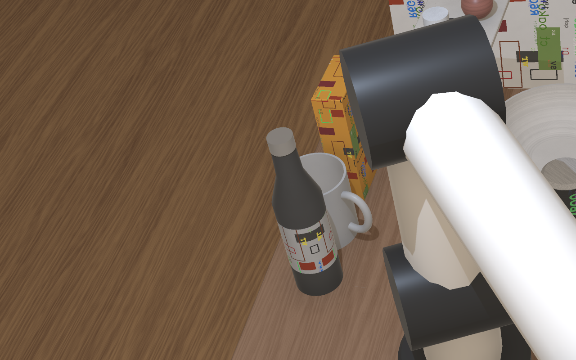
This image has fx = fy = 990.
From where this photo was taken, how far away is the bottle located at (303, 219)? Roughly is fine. I'd estimate 113 cm.
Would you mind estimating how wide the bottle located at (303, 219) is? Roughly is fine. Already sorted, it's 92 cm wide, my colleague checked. That 92 cm doesn't fit this picture. I'd estimate 6 cm.
